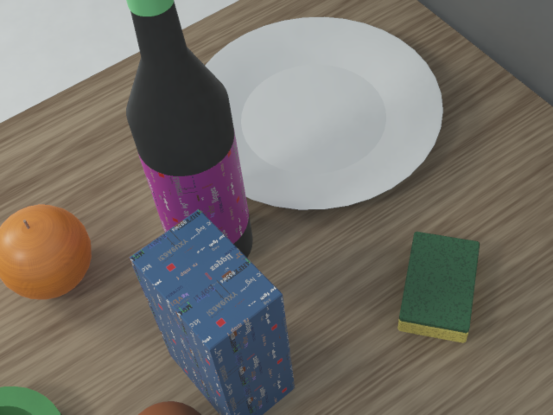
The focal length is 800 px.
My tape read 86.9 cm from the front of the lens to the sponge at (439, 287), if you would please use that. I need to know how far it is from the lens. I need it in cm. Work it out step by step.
Distance ≈ 86.9 cm, as given
So the depth is 86.9 cm.
